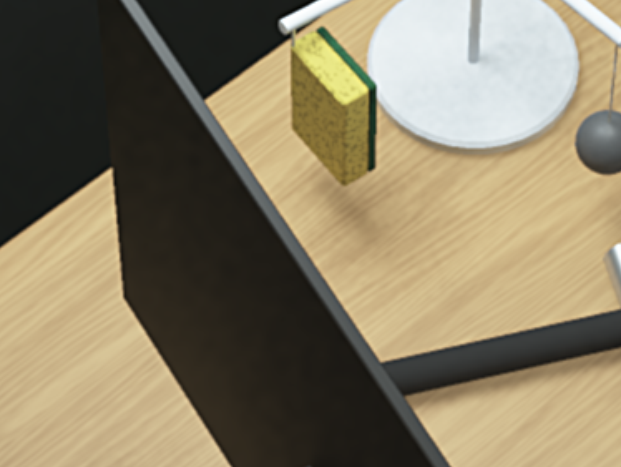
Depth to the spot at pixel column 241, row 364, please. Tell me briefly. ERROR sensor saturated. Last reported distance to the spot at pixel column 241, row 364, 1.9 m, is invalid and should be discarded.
2.06 m or so.

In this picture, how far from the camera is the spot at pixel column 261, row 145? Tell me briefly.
2.48 m.

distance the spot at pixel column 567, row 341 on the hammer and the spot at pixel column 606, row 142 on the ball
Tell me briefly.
approx 0.13 m

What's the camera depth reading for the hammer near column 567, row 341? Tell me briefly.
Around 2.36 m.

